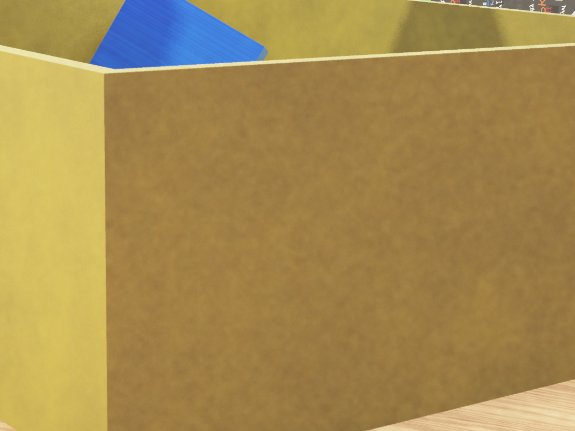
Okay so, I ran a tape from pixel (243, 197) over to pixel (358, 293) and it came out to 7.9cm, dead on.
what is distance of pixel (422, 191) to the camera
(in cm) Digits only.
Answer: 64.9
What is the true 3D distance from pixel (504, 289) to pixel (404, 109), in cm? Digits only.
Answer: 11.3
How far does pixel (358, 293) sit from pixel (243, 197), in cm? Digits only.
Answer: 7.9
